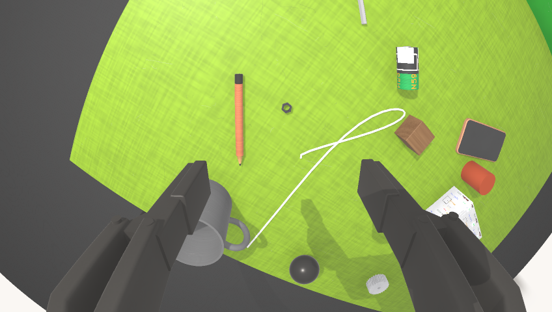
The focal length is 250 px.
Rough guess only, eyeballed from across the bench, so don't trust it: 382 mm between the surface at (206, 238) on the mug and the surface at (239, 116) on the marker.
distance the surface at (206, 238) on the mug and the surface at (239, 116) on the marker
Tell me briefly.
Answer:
Around 200 mm, point to point.
